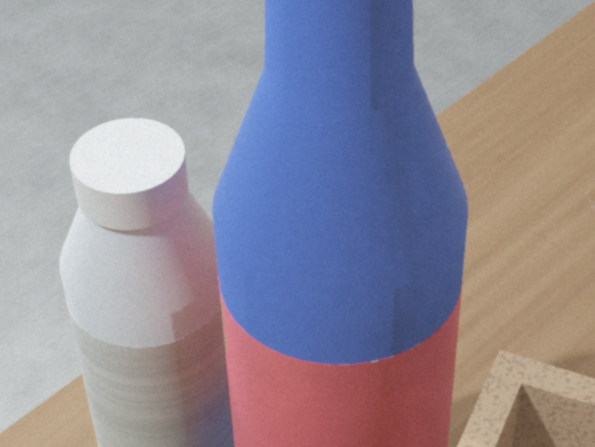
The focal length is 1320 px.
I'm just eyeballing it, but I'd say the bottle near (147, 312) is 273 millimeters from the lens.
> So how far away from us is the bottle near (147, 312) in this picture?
357 millimeters
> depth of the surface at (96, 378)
384 millimeters
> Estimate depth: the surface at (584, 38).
586 millimeters
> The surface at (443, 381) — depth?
330 millimeters
